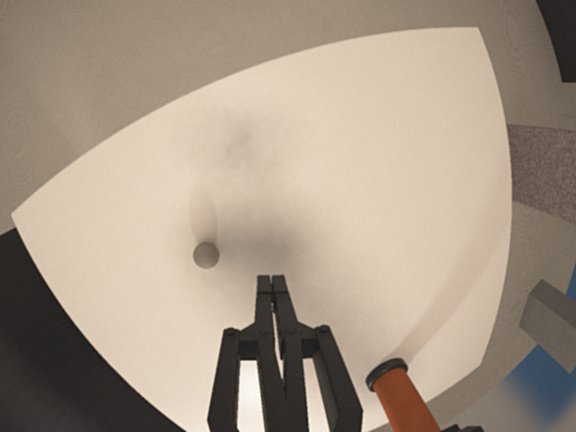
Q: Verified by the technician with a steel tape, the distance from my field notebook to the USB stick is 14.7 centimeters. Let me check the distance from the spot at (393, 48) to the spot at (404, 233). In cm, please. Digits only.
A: 24.2
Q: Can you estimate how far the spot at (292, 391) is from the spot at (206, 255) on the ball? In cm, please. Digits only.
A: 20
